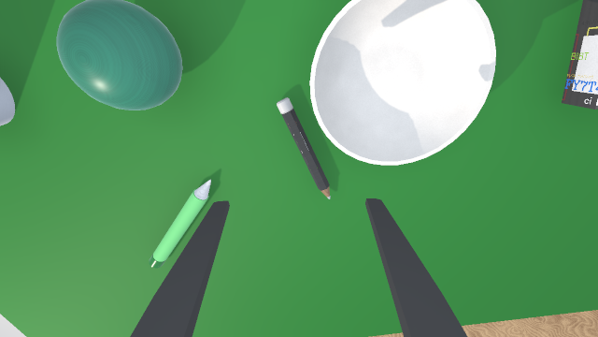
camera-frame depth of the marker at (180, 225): 24 cm
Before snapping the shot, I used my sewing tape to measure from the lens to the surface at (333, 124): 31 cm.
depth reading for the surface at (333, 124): 31 cm
